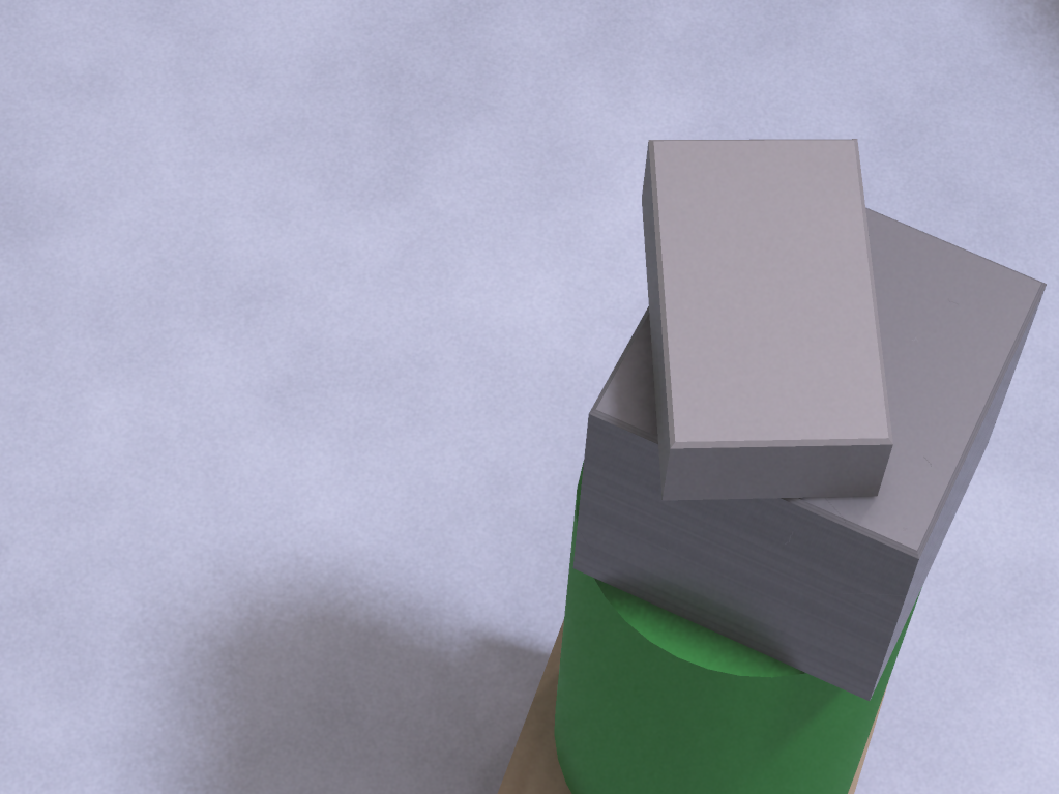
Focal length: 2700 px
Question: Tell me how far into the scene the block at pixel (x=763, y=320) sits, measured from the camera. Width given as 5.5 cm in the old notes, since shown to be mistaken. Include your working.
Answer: Actual span ≈ 2.5 cm
Endpoints: (650, 325), (877, 310)
Span in the image = √((877 − 650)² + (325 − 310)²) = 227 px
Distance from the camera = focal length × actual span ÷ span in the image = 2700 × 2.5 ÷ 227 = 29.7 cm
